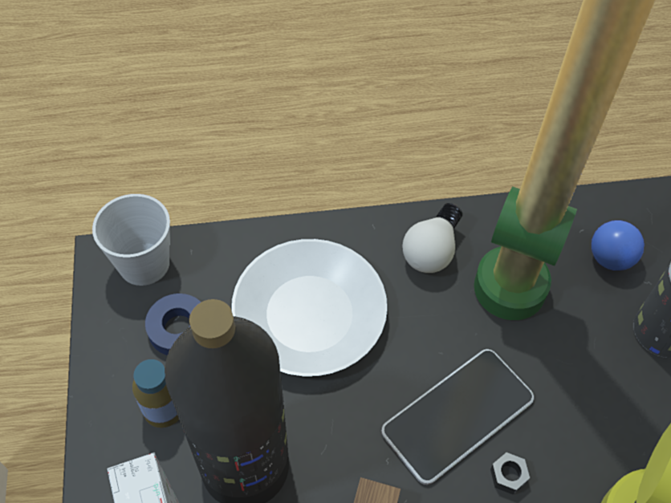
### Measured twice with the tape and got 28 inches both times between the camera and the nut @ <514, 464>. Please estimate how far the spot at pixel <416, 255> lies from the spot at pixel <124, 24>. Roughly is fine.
Roughly 55 inches.

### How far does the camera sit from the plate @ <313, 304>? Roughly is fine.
Roughly 31 inches.

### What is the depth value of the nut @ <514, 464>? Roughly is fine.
28 inches.

